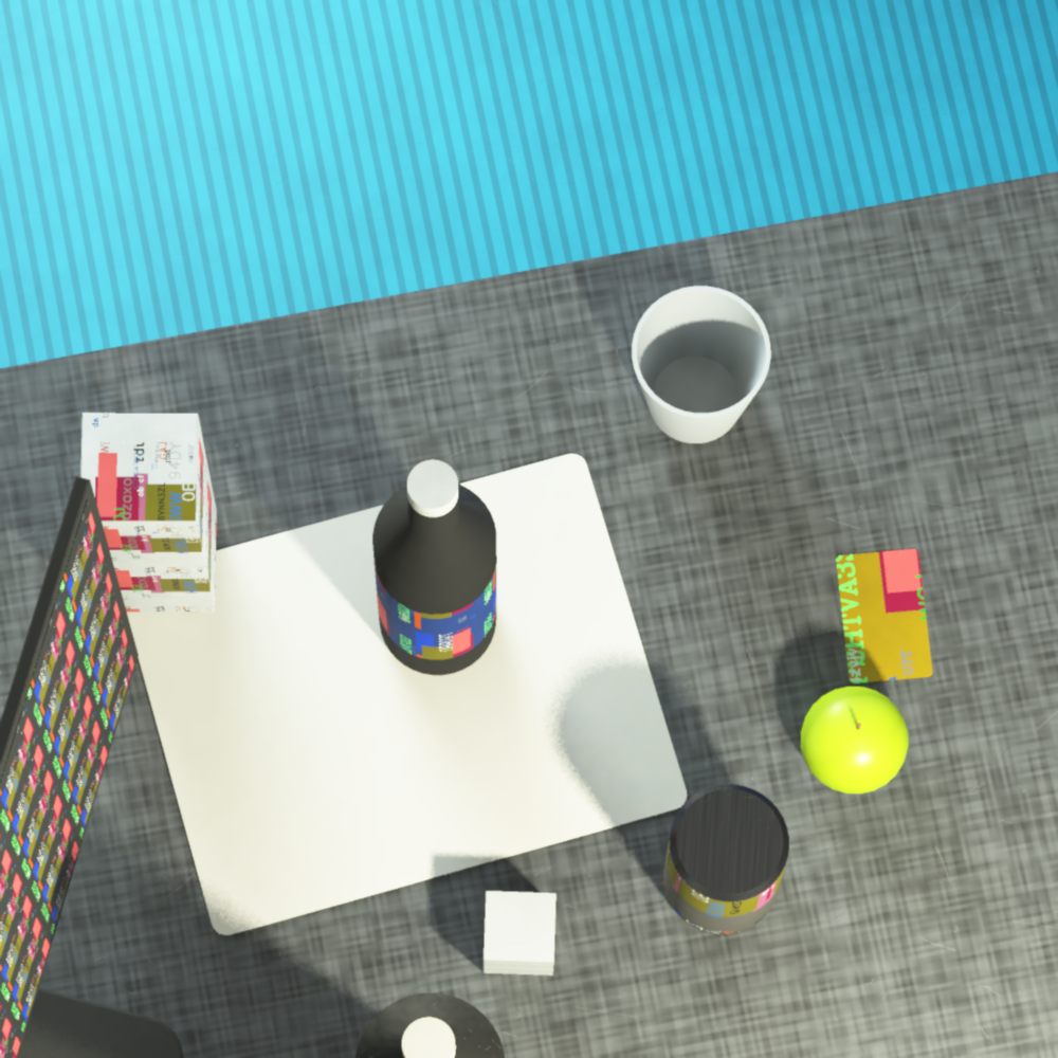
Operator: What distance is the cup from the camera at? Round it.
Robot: 3.1 metres
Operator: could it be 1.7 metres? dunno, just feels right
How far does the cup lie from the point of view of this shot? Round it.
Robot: 3.1 metres
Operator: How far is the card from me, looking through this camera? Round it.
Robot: 3.1 metres
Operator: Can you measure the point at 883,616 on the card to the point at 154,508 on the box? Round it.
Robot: 0.5 metres
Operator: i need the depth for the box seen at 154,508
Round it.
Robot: 2.9 metres
